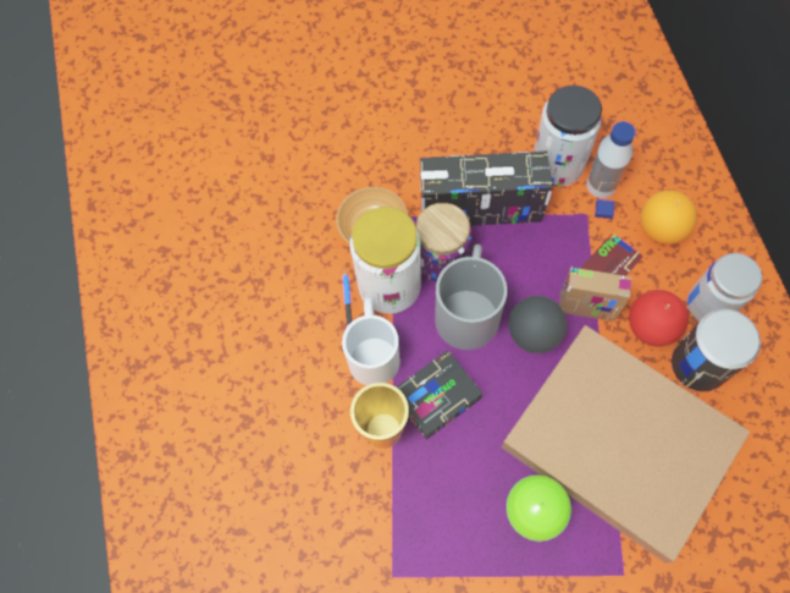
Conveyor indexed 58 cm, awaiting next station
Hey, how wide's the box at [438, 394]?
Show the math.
Depth ≈ 95.9 cm
Opposite edges: (408, 416), (465, 372)
Size in the image = √((465 - 408)² + (416 - 372)²) = 72 px
Focal length ≈ 770 px
Actual size = depth · size in the image / focal length = 95.9 · 72 / 770 = 9.0 cm
